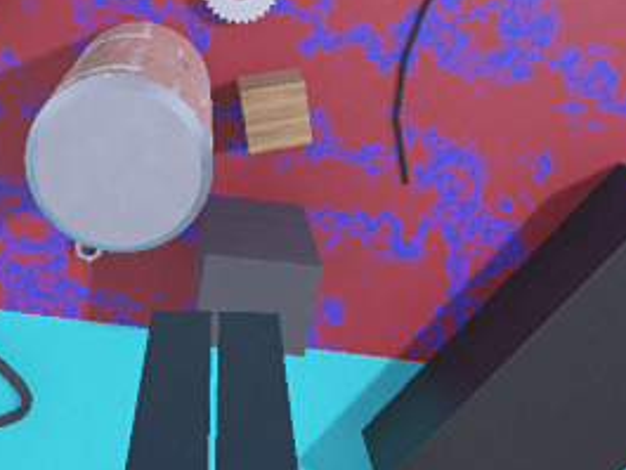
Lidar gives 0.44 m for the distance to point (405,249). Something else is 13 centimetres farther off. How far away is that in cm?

57 centimetres

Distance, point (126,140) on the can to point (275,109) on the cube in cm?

11.2 centimetres

